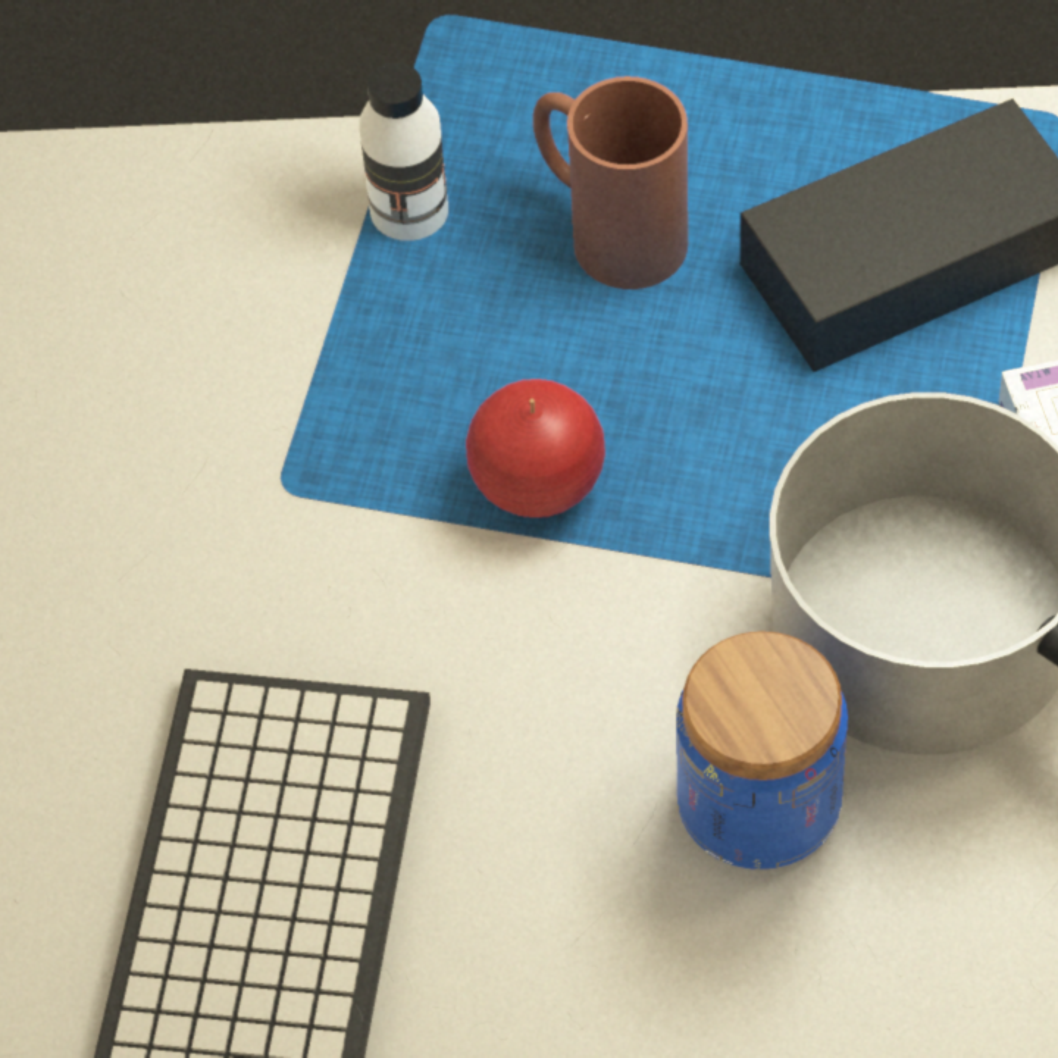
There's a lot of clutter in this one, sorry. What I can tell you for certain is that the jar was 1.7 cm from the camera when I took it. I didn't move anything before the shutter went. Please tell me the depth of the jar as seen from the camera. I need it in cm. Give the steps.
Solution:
1.7 cm can't be right, so I'll go by the picture.
True size ≈ 12.7 cm
Endpoints: (761, 632), (761, 869)
Size in pixels = 869 − 632 = 237 px
Focal length ≈ 3400 px
Depth = focal length × true size / size in pixels = 3400 × 12.7 / 237 = 182.2 cm
